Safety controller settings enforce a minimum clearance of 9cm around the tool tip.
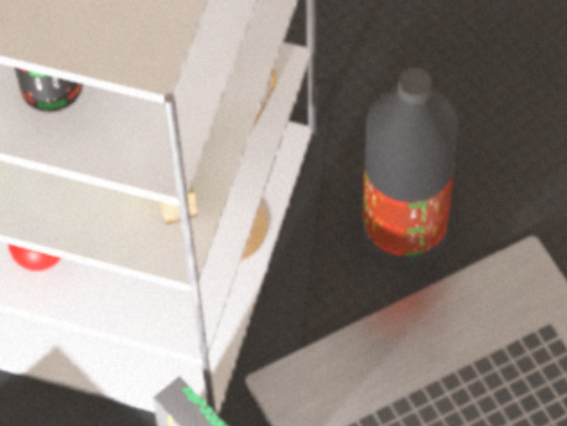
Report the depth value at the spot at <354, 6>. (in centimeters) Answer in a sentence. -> The camera sees the spot at <354, 6> at a depth of 225cm.
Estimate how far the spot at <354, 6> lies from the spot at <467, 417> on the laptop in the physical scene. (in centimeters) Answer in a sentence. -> Measured in 3D, the distance from the spot at <467, 417> on the laptop to the spot at <354, 6> is 52cm.
